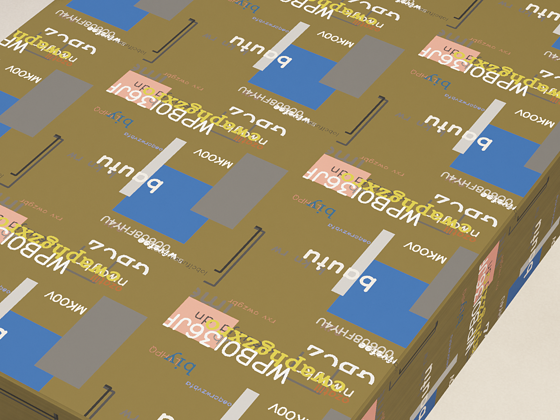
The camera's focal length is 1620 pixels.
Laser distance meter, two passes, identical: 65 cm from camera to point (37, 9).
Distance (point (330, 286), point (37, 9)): 23.5 cm
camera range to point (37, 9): 65 cm
